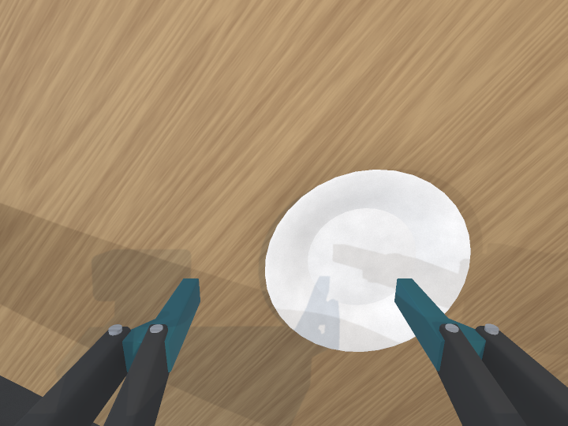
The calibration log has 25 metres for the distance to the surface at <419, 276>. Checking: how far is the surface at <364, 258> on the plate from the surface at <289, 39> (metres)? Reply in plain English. approx 0.179 metres
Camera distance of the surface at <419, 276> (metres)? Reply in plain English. About 0.285 metres, going by the photo. Is 25 metres a typo?
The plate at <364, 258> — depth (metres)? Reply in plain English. The plate at <364, 258> sits about 0.282 metres away.
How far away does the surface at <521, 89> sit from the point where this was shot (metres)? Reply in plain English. It's roughly 0.242 metres from the lens.
